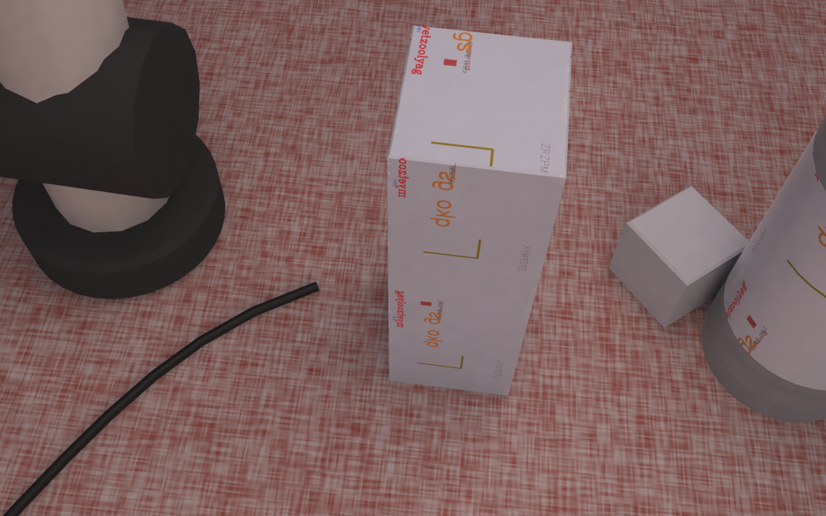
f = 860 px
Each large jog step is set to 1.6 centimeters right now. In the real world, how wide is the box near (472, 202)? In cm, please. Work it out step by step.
Distance: about 33.2 cm
Edge pixels: (387, 202), (554, 220)
Span in the image = sqrt((554 - 387)^2 + (220 - 202)^2) = 168 px
Actual span = distance * span in the image / focal length = 33.2 * 168 / 860 = 6.5 cm
